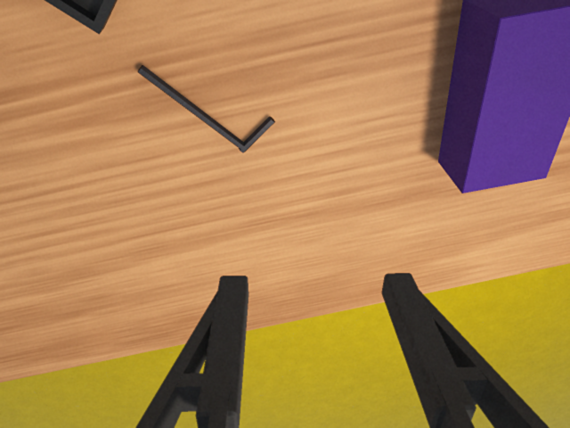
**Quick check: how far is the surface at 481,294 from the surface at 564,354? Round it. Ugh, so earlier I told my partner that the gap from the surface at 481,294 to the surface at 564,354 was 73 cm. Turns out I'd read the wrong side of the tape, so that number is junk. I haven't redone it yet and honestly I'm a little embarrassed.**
approx. 90 cm

